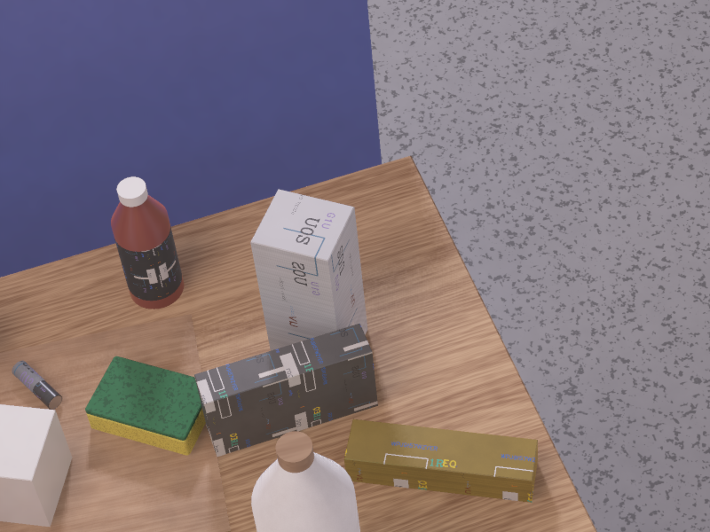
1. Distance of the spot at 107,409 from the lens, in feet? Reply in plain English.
The camera is separated from the spot at 107,409 by 5.9ft.
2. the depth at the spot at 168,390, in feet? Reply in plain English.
The range from the camera to the spot at 168,390 is 5.9ft.
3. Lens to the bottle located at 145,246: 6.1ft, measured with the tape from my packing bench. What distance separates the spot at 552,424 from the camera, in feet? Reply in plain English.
The range from the camera to the spot at 552,424 is 9ft.
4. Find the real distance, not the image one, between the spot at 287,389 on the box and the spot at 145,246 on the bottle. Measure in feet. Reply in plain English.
Going straight from the spot at 287,389 on the box to the spot at 145,246 on the bottle covers 0.8ft.
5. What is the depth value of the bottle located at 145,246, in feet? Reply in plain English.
The distance between the lens and the bottle located at 145,246 is 6.1ft.
